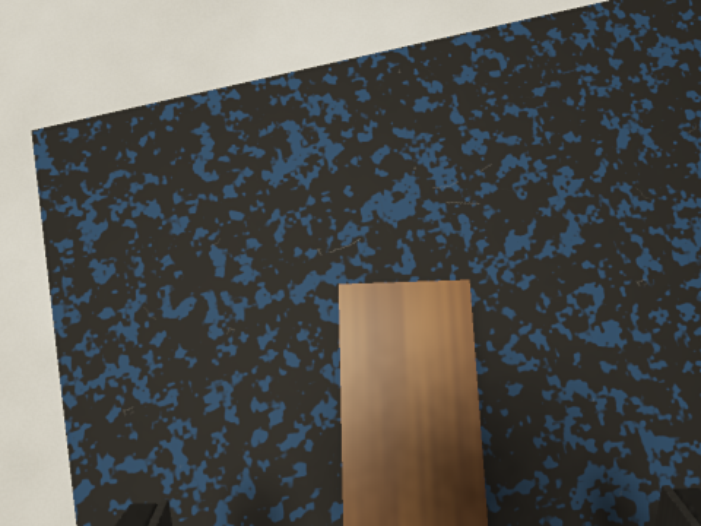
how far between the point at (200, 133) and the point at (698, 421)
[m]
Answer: Roughly 0.18 m
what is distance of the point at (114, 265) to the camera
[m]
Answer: Roughly 0.19 m
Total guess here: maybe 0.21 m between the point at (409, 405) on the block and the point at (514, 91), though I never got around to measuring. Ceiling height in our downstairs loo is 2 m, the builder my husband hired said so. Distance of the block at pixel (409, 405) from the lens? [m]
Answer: Roughly 0.15 m
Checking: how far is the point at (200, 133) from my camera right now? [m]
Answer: Roughly 0.2 m
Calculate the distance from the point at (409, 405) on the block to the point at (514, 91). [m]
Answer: Roughly 0.11 m
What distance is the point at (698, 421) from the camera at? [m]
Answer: Roughly 0.17 m
